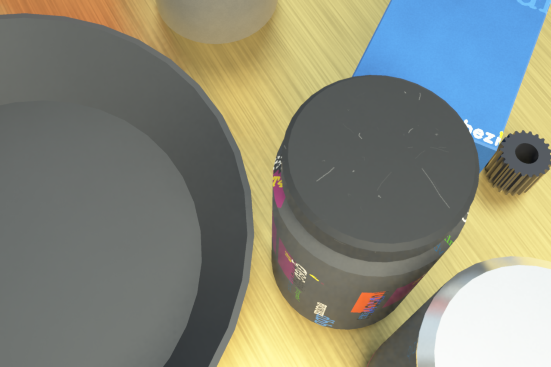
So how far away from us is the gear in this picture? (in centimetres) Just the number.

30

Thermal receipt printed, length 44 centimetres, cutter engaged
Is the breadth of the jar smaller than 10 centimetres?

Yes.

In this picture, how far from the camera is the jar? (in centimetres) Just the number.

19

